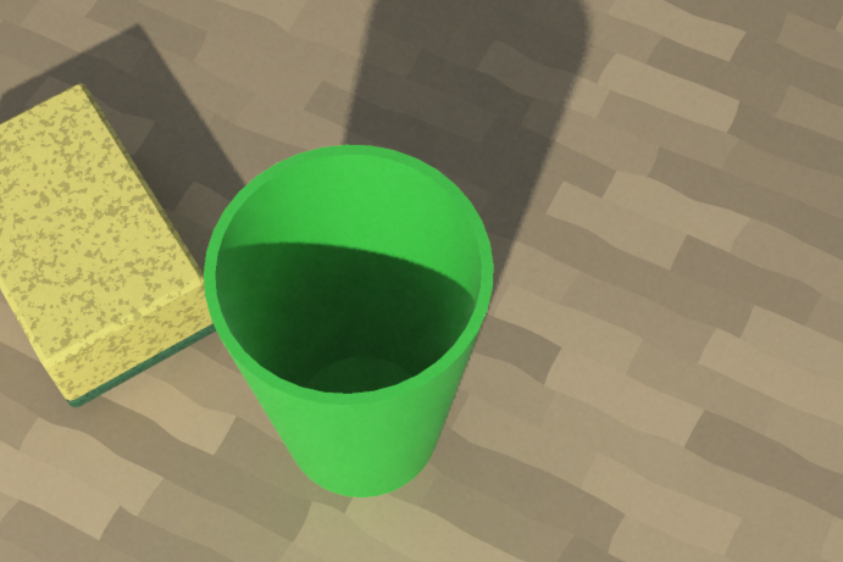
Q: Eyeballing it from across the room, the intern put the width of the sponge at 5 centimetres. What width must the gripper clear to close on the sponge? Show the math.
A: Depth ≈ 43.2 cm
Opposite edges: (0, 286), (157, 199)
Apparent size = √((157 - 0)² + (286 - 199)²) = 179 px
Focal length ≈ 1320 px
Actual size = depth · apparent size / focal length = 43.2 · 179 / 1320 = 5.9 cm
